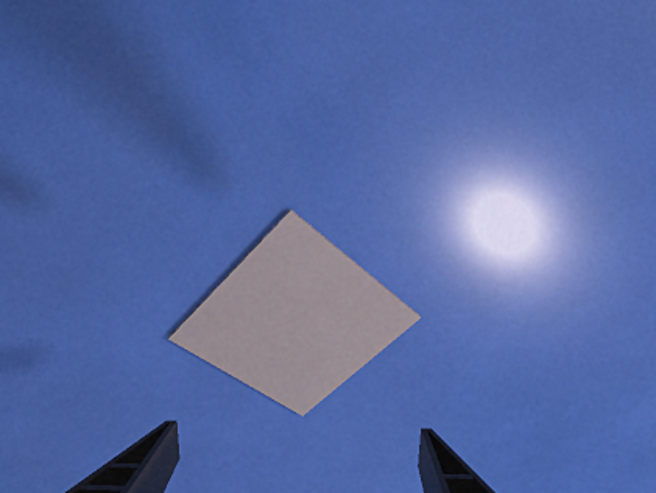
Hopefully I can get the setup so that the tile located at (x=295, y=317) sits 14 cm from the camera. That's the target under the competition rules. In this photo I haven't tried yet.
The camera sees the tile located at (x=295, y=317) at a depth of 23 cm.
